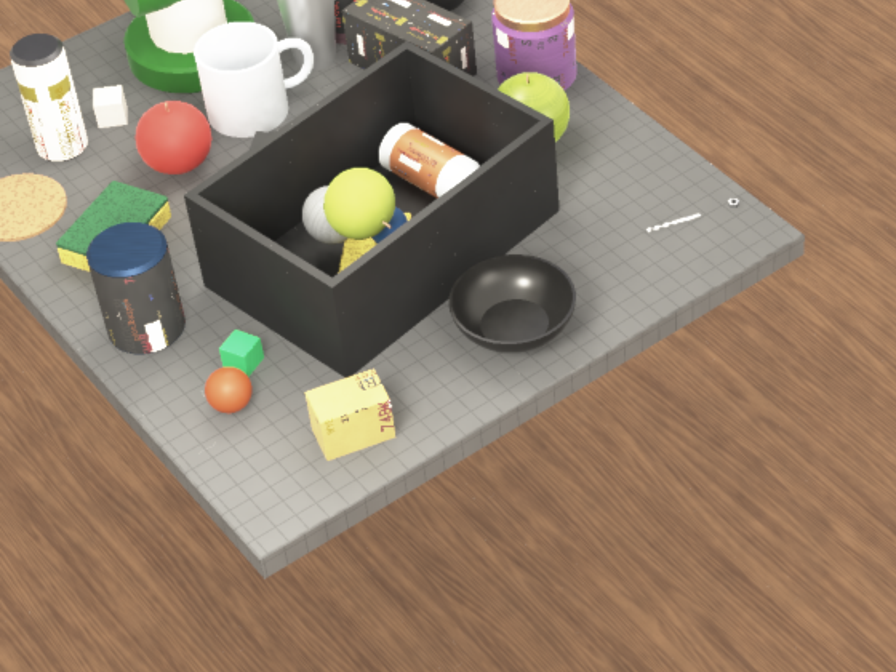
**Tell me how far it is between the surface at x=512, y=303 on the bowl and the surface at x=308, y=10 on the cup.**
Around 1.4 feet, point to point.

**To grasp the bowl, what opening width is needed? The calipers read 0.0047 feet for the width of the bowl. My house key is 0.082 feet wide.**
That 0.0047 feet doesn't fit this picture. I'd estimate 0.4 feet.

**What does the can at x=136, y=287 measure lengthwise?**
I'd say 0.4 feet.

